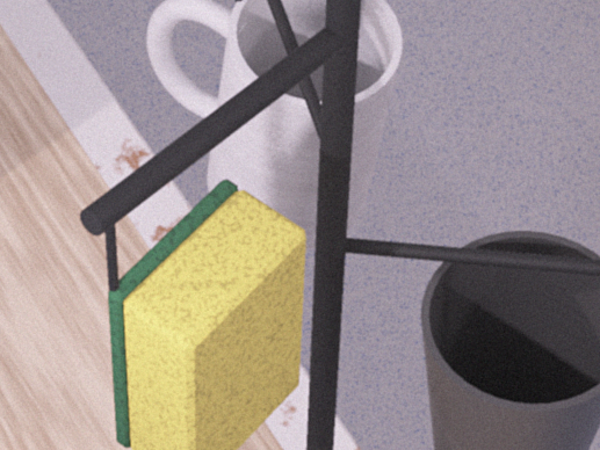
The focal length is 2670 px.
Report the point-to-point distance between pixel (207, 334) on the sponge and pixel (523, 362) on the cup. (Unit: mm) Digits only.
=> 232
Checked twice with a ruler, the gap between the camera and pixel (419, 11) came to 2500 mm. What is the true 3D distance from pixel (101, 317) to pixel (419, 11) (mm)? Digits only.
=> 1158
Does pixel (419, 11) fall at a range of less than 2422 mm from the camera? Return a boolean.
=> false
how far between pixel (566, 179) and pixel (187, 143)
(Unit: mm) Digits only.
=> 1510
